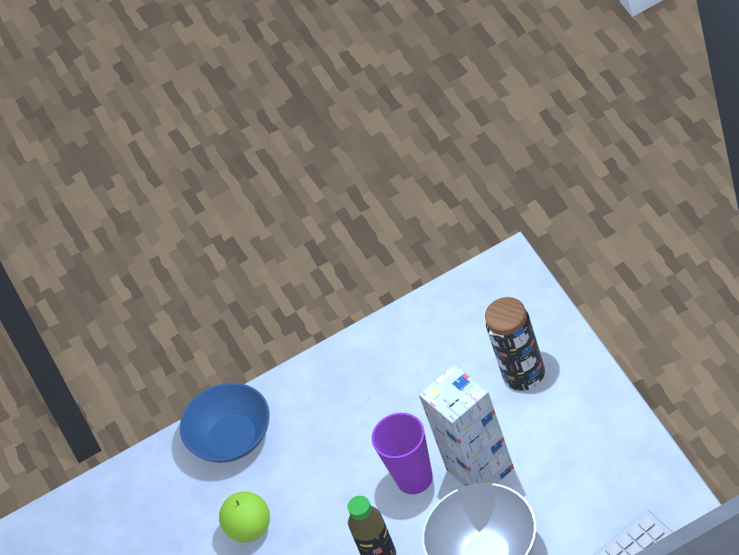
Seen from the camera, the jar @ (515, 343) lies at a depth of 13.1 ft.
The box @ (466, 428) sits 12.7 ft from the camera.
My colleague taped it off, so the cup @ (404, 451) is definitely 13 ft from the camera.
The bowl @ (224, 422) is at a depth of 13.4 ft.
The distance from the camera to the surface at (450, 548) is 12.7 ft.
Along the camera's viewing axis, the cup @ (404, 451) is 13 ft out.
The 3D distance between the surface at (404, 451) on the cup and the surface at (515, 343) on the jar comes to 0.7 ft.
